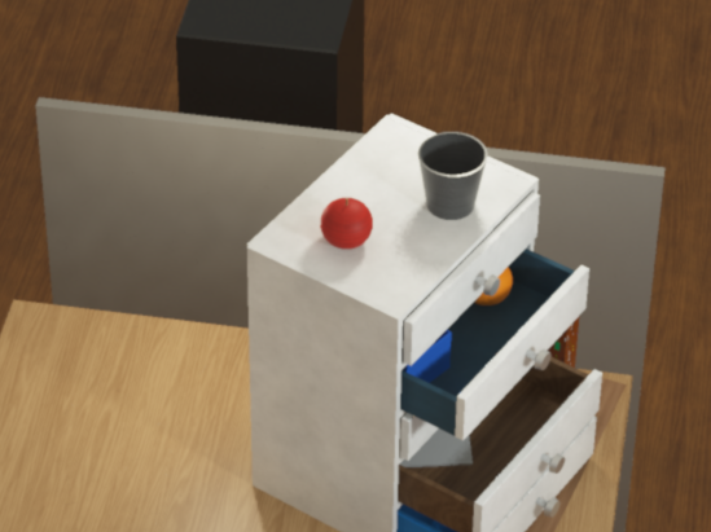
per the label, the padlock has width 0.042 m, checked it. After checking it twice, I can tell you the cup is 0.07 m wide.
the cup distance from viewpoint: 3.29 m.
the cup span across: 0.07 m.
